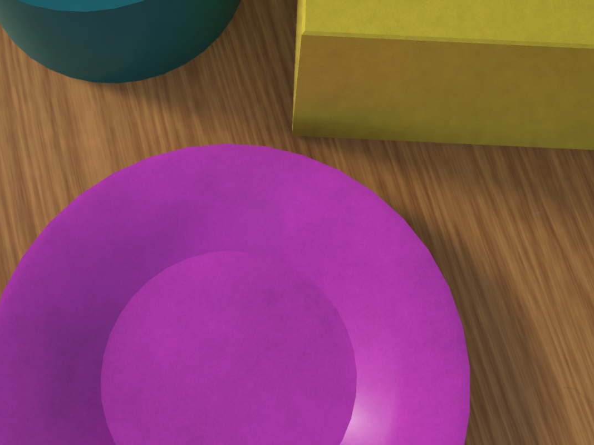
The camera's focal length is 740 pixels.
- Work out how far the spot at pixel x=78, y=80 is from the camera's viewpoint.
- Its depth is about 10.4 inches.
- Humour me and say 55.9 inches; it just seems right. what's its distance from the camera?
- I'd say 10.4 inches.
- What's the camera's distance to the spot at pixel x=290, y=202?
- Estimated at 9.5 inches.
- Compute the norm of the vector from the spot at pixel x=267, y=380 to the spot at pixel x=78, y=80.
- Looks like 4.9 inches.
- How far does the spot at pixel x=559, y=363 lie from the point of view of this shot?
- It's roughly 9.7 inches from the lens.
